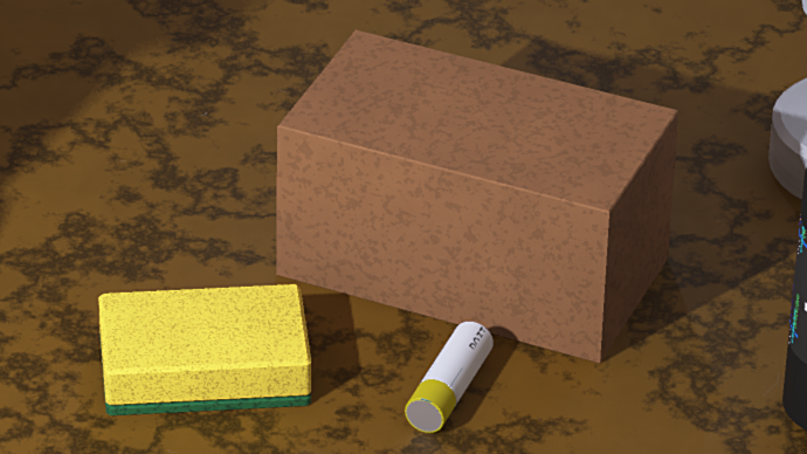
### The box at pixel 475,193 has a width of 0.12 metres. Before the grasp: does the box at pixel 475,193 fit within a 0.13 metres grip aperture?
yes

